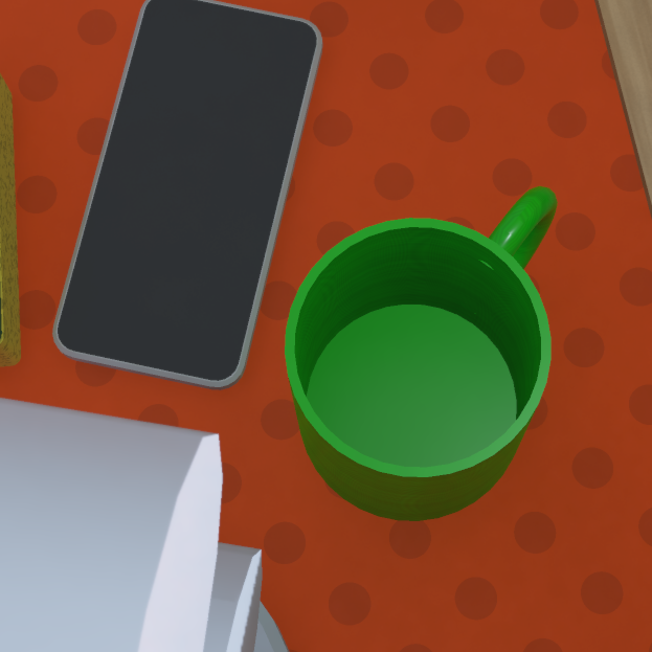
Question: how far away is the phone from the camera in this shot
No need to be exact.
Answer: ~63 centimetres

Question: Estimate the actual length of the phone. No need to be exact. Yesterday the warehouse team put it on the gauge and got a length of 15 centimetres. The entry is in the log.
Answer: 15 centimetres

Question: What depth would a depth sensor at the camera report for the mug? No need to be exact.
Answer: ~64 centimetres

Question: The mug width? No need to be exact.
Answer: ~8 centimetres

